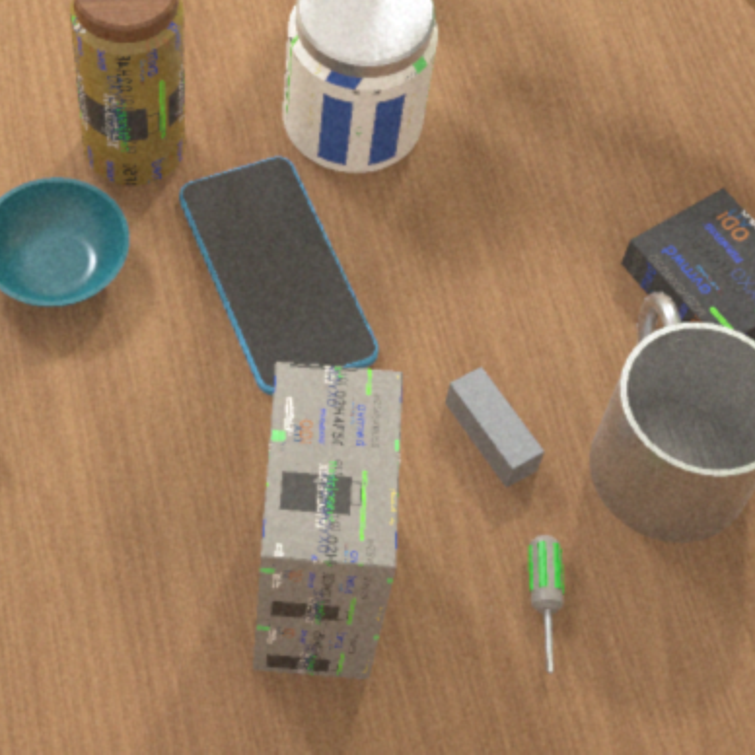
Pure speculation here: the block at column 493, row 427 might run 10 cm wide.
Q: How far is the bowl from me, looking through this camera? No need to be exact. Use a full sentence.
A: Measured from the camera, the bowl is 104 cm away.
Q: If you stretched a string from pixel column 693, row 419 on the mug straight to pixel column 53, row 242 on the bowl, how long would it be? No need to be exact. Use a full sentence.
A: A straight line from pixel column 693, row 419 on the mug to pixel column 53, row 242 on the bowl would be 38 cm long.
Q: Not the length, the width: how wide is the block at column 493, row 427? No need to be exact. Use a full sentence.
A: The true width of the block at column 493, row 427 is 3 cm.
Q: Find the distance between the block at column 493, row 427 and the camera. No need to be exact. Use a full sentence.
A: The camera depth at the block at column 493, row 427 is 96 cm.
